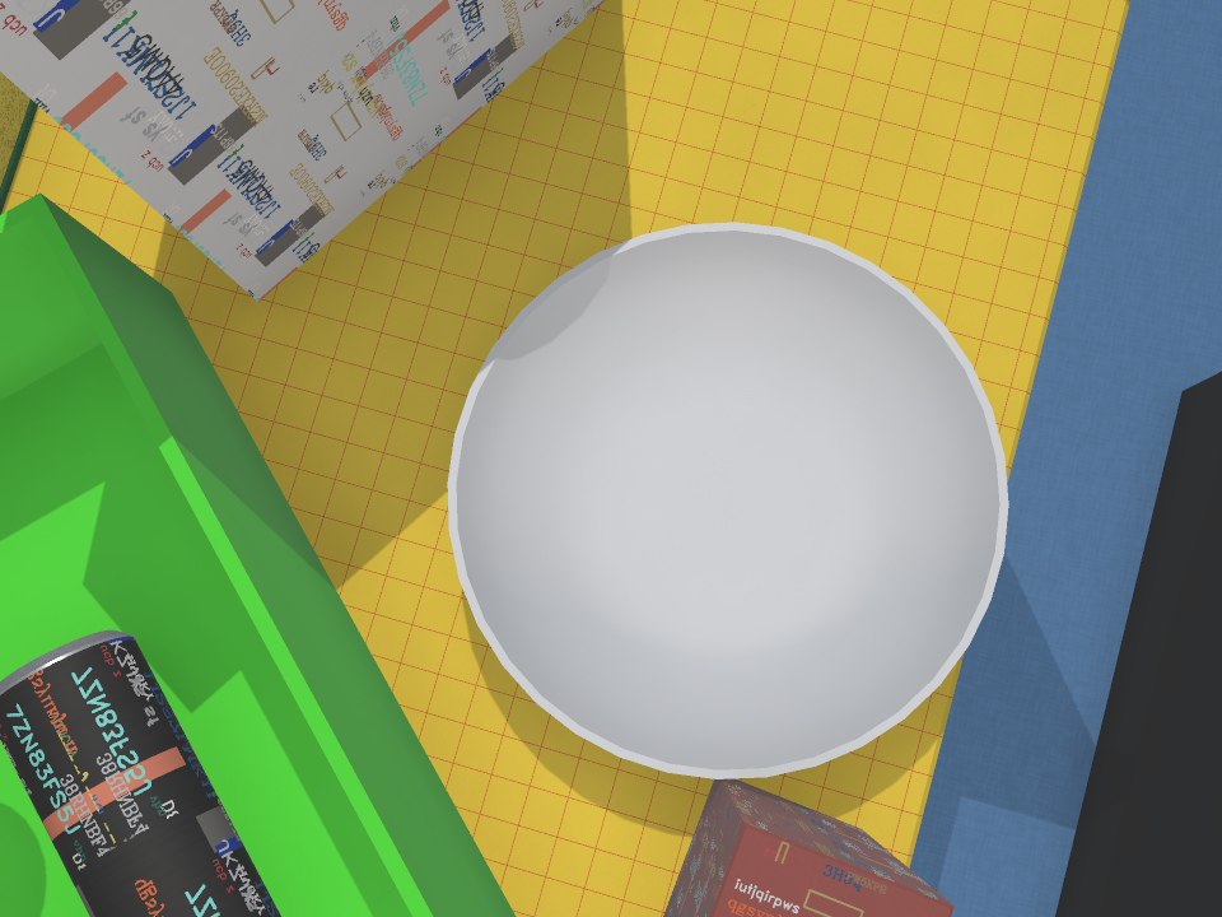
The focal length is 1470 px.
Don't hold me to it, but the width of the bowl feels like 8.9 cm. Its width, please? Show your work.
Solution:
Distance from the camera ≈ 49.6 cm
Endpoints: (529, 302), (924, 698)
Span in the image = sqrt((924 - 529)^2 + (698 - 302)^2) = 559 px
True span = distance from the camera * span in the image / focal length = 49.6 * 559 / 1470 = 18.9 cm
